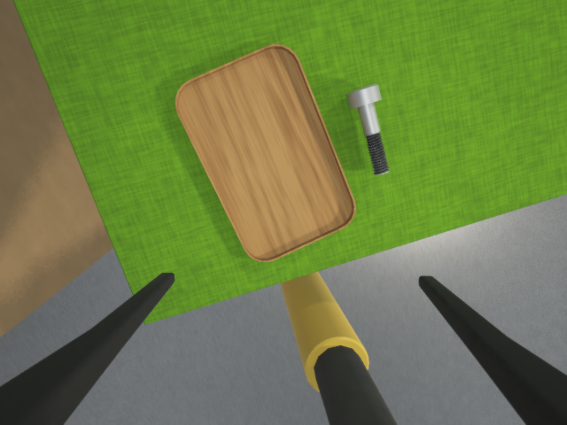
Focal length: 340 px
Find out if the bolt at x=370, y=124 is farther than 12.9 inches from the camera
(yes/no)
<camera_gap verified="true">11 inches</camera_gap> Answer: no
